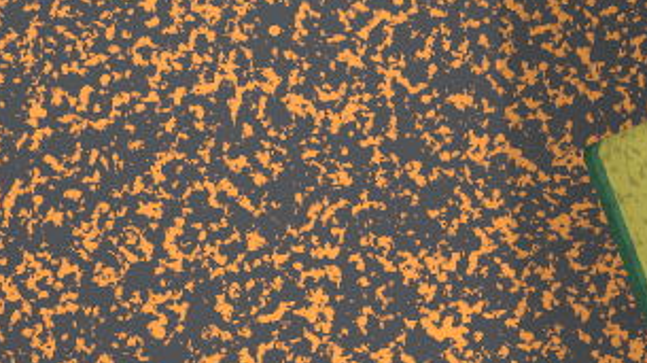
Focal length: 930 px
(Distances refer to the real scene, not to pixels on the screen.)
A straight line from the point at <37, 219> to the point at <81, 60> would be 31 mm long.
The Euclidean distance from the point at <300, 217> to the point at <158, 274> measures 29 mm.
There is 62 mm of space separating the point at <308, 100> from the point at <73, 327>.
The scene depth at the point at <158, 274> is 173 mm.
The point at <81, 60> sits 176 mm from the camera.
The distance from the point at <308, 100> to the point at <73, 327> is 62 mm.
